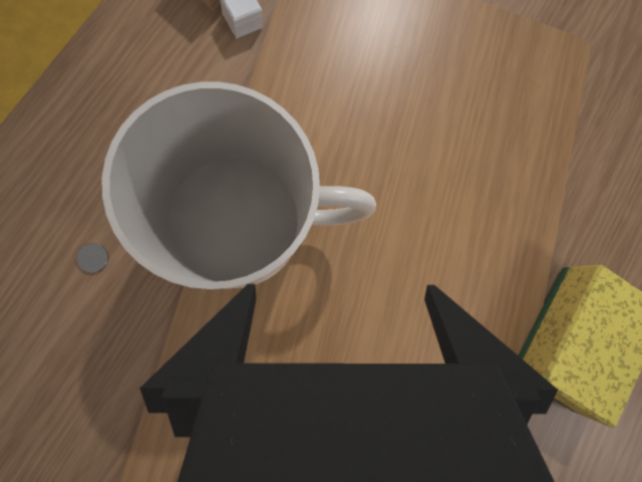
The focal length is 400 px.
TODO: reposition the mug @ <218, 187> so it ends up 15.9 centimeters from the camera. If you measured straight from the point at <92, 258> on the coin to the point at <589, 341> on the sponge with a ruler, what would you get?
The distance is about 32.5 centimeters.
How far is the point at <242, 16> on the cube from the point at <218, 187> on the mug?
11.7 centimeters
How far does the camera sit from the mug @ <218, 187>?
Approximately 26.7 centimeters.
